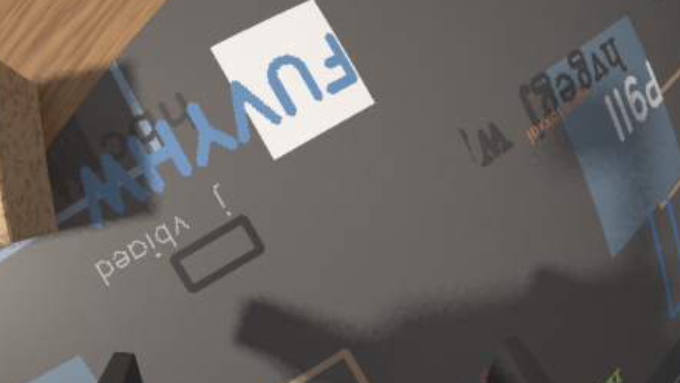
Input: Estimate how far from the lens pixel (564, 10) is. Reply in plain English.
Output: I'd say 0.205 metres.
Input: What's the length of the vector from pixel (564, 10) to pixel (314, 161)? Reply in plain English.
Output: Estimated: 0.159 metres.
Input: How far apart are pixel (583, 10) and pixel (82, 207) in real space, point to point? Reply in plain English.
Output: Approximately 0.258 metres.
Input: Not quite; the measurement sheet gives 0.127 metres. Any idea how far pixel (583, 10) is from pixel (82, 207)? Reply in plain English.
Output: The stated value is 0.127 metres.
